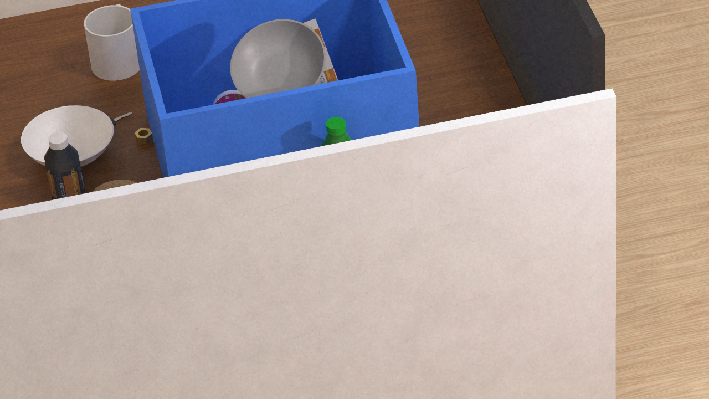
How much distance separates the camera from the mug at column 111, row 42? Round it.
4.1 m
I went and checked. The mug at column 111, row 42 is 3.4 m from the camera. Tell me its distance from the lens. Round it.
3.4 m
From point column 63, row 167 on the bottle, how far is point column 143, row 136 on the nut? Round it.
0.2 m
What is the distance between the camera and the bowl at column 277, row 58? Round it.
3.2 m
